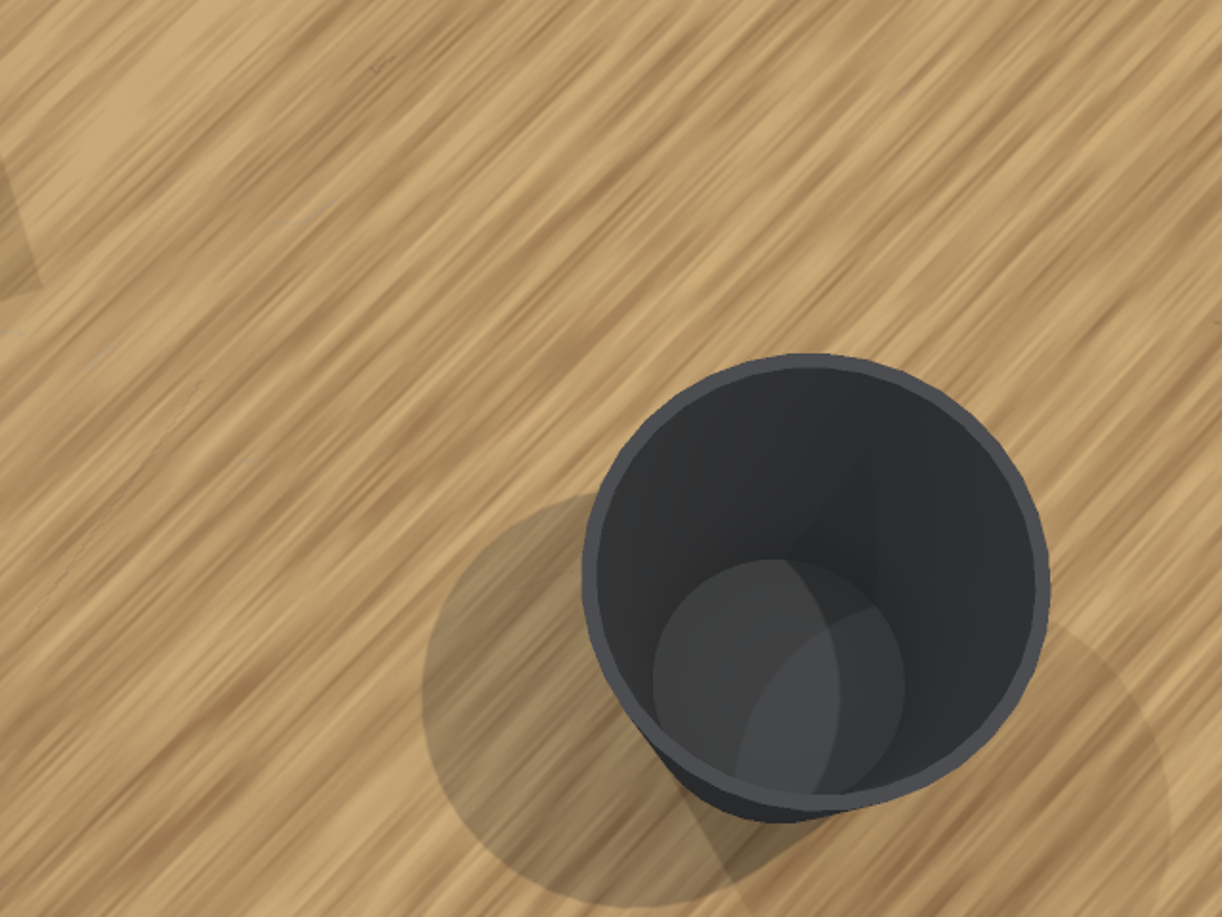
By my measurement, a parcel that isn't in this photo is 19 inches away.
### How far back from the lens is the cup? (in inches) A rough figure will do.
25

